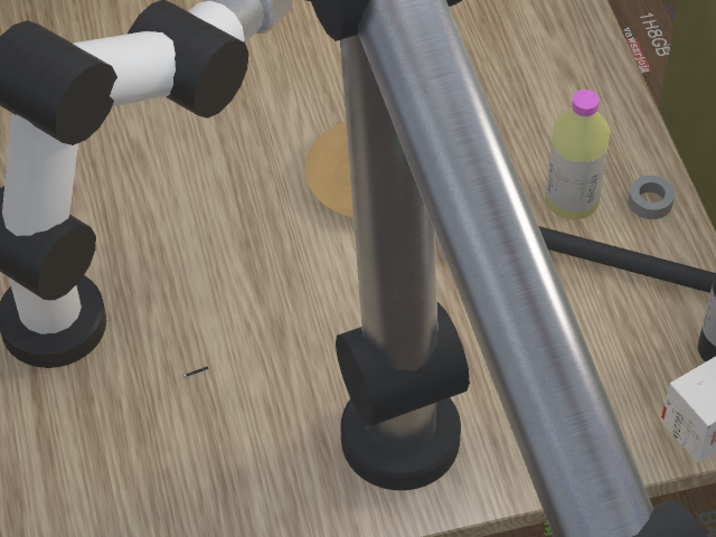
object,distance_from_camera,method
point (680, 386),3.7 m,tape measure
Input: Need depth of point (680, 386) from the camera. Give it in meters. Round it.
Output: 3.7 m
